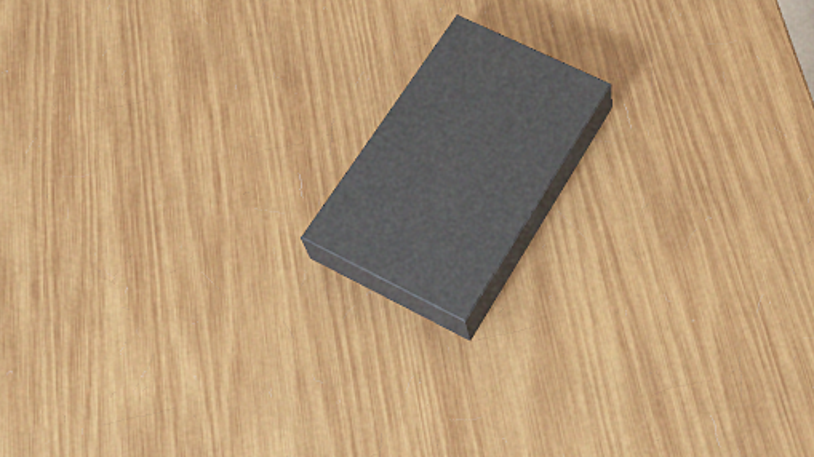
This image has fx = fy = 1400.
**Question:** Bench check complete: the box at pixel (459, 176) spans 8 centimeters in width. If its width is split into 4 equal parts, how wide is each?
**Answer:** 2 centimeters.

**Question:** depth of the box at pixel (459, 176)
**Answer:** 57.7 centimeters.

